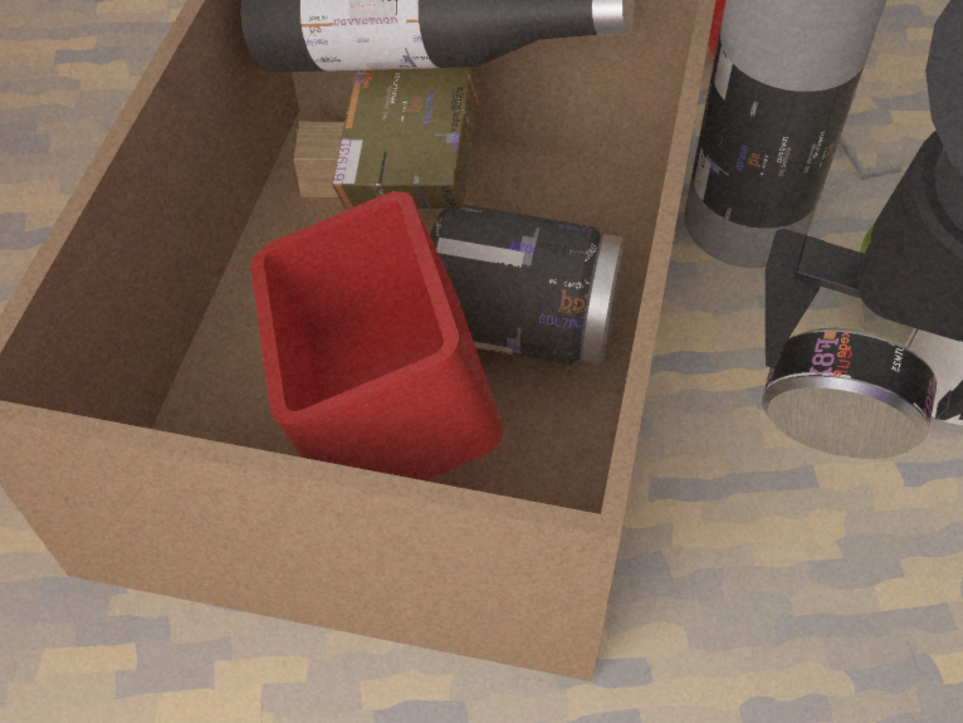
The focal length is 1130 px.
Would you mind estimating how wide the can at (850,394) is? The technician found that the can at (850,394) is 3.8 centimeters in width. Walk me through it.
Physical span = 3.8 cm (your figure)
There's nothing to calculate: the width is 3.8 cm.
